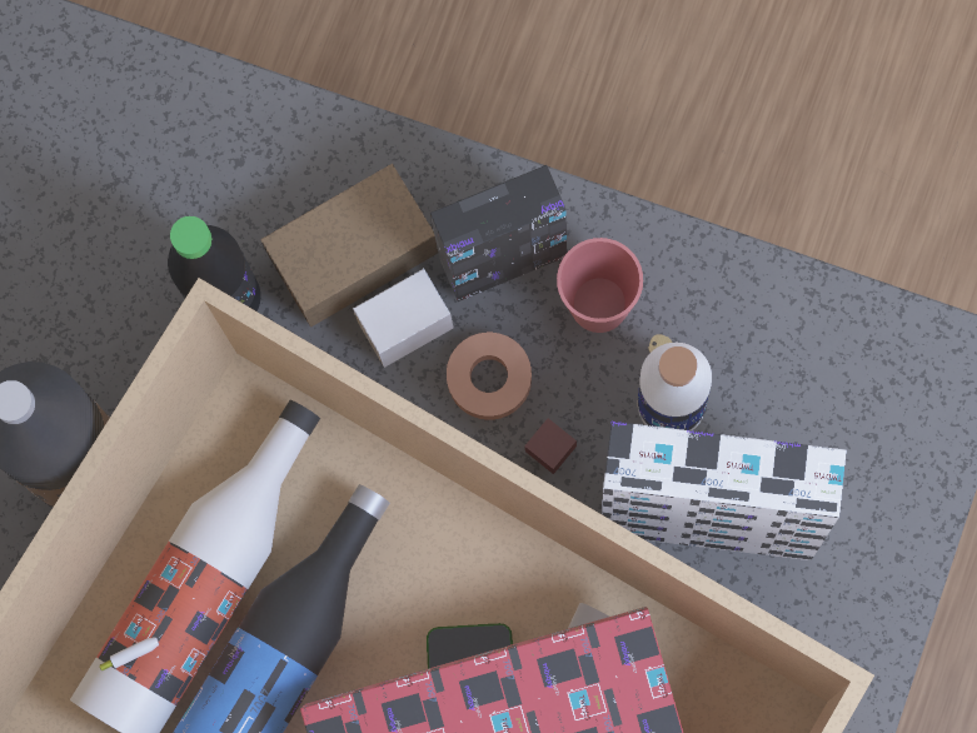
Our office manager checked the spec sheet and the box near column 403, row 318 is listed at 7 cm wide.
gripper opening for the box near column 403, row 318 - 7 cm.
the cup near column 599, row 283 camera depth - 250 cm.
